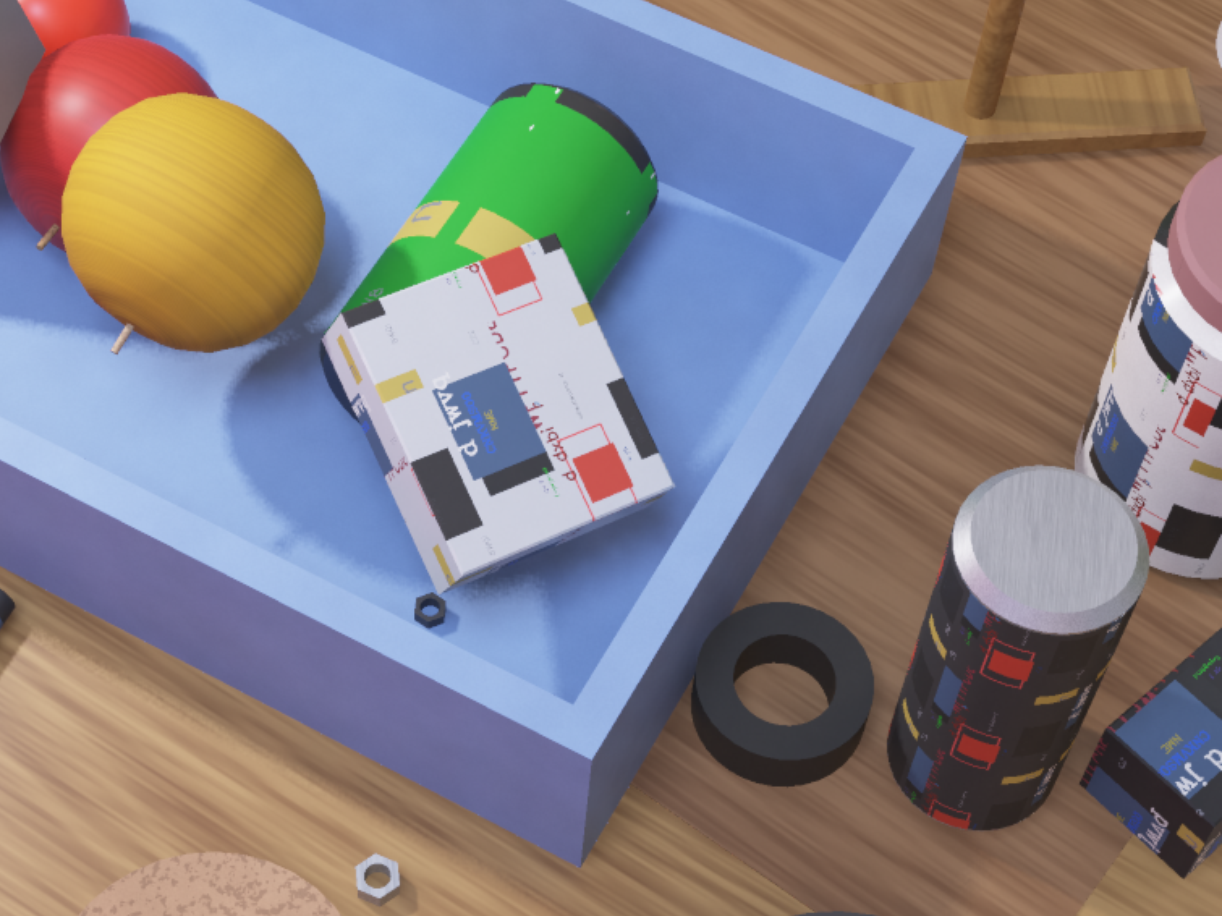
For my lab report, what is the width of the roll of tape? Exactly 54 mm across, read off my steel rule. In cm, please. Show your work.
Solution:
Real span = 5.4 cm (given)
Answer: 5.4 cm
